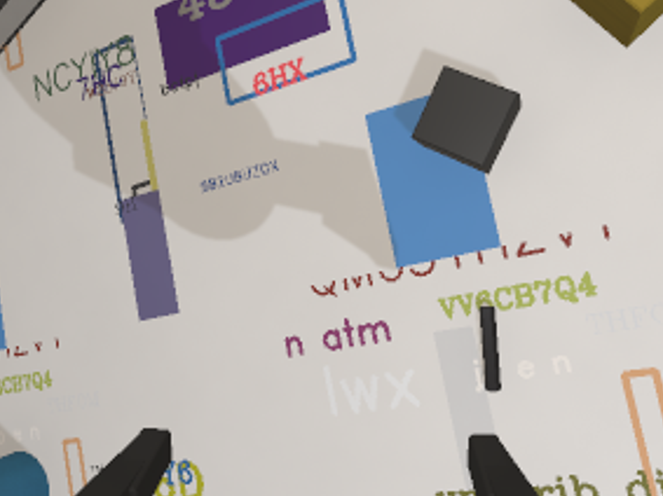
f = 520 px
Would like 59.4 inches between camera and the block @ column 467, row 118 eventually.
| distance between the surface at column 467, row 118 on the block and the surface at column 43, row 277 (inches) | 10.2 |
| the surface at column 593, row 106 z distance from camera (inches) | 7.8 |
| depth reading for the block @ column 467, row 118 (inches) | 7.8 |
